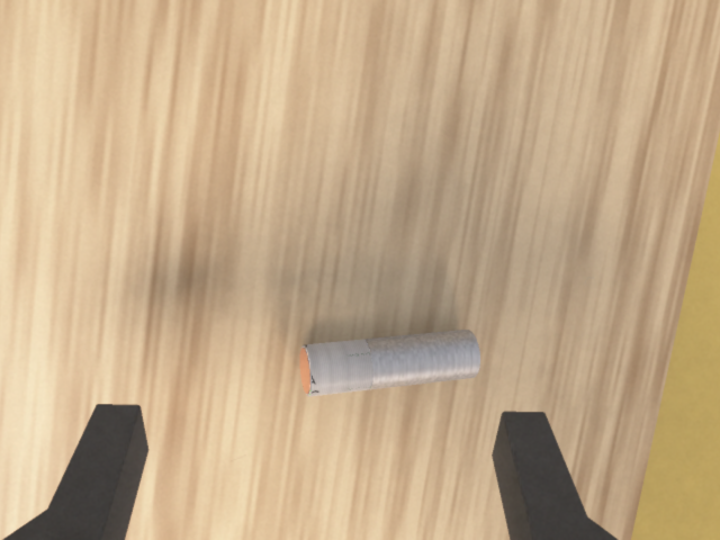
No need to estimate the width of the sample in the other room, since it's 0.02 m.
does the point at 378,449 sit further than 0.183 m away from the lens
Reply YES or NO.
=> YES
